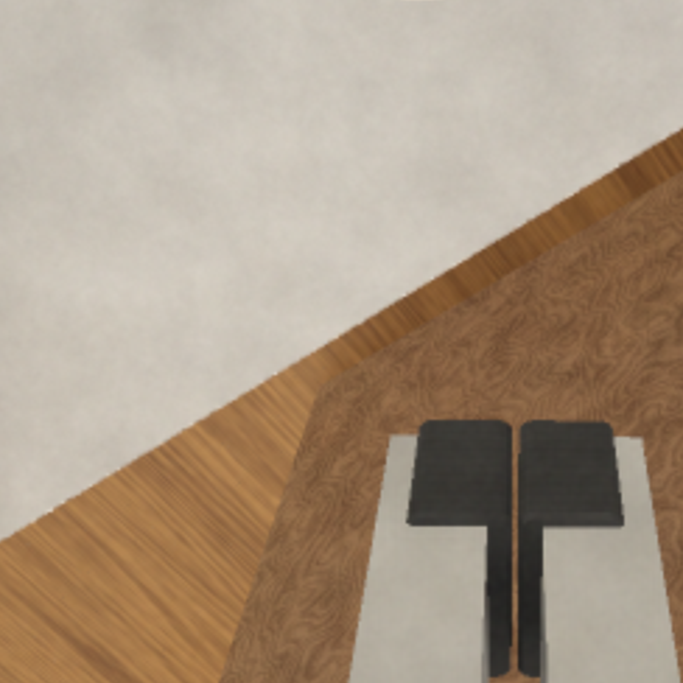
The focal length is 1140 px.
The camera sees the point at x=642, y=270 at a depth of 121 cm.
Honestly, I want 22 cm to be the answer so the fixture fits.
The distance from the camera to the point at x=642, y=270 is 121 cm.
